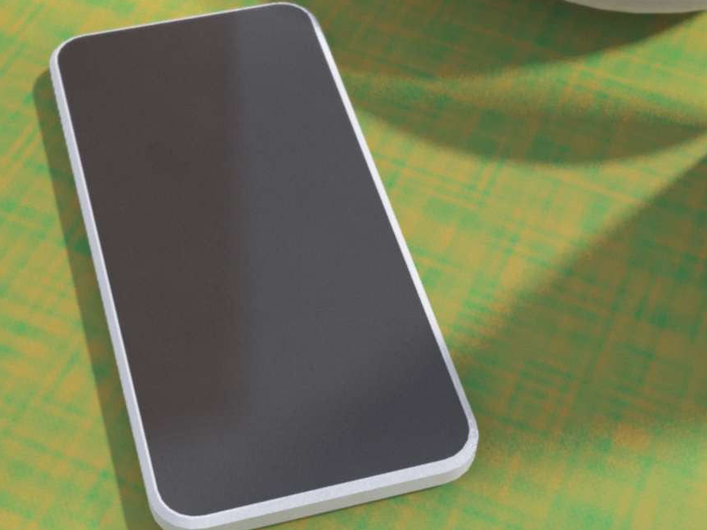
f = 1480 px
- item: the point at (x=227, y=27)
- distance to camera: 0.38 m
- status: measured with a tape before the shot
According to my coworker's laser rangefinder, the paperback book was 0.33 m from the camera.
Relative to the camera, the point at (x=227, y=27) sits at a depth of 0.38 m.
